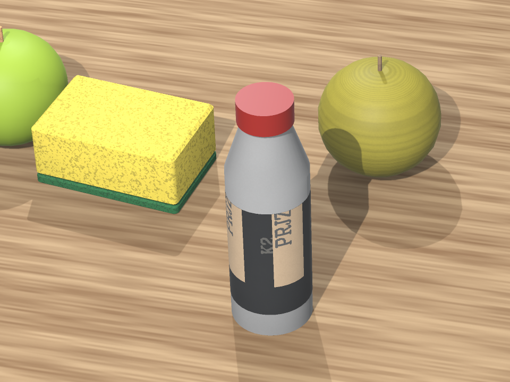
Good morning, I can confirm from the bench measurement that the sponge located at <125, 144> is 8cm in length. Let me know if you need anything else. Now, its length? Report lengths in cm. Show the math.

Physical span = 8.0 cm (from the question)
Answer: 8.0 cm
